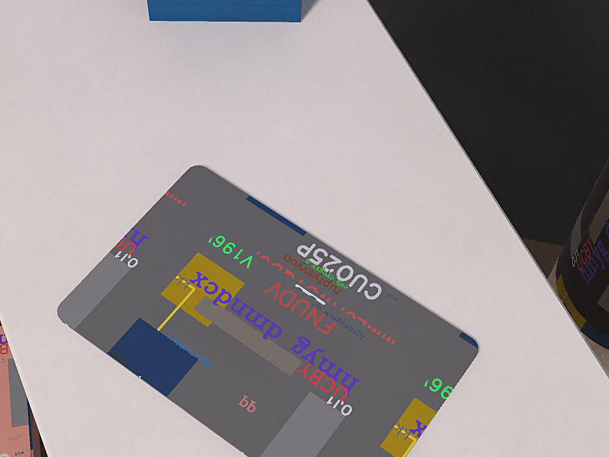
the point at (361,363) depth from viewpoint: 0.243m
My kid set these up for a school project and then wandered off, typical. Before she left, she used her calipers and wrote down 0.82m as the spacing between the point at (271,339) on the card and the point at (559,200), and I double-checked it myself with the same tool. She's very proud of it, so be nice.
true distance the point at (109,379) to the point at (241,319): 0.033m
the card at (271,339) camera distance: 0.244m
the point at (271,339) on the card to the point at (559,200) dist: 0.82m
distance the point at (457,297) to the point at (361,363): 0.03m
